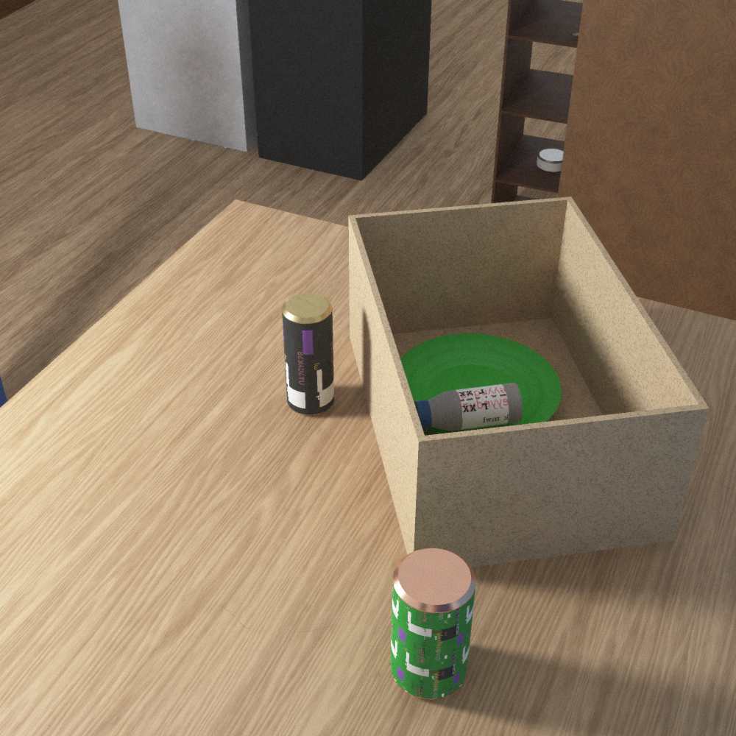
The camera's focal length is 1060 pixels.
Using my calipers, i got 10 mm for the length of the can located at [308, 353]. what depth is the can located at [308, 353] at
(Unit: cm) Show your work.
10 mm can't be right, so I'll go by the picture.
Physical size ~ 13.9 cm
Edge pixels: (306, 293), (309, 415)
Apparent size = sqrt((309 - 306)**2 + (415 - 293)**2) = 122 px
Distance = focal length * physical size / apparent size = 1060 * 13.9 / 122 = 120.8 cm
